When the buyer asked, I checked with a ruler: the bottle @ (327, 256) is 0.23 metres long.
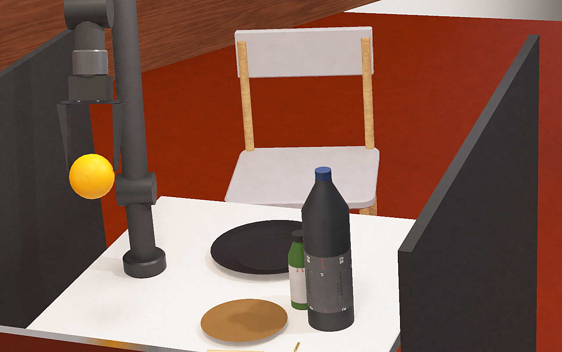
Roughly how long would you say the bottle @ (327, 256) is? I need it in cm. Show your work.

True size = 23.0 cm, as given
Answer: 23.0 cm
